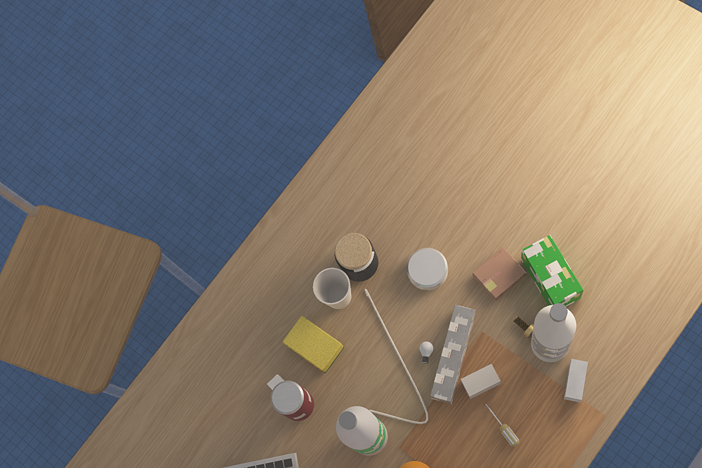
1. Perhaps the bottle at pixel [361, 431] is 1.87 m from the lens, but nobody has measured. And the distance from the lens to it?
roughly 1.76 m
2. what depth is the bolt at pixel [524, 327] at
roughly 1.98 m
